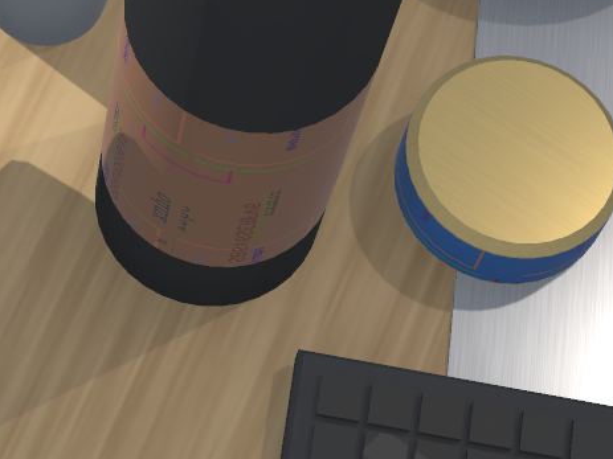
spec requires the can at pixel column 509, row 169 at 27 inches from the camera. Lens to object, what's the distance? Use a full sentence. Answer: The distance between the lens and the can at pixel column 509, row 169 is 37.6 inches.
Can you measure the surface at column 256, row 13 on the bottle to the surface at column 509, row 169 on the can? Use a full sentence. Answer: The surface at column 256, row 13 on the bottle and the surface at column 509, row 169 on the can are 9.2 inches apart.
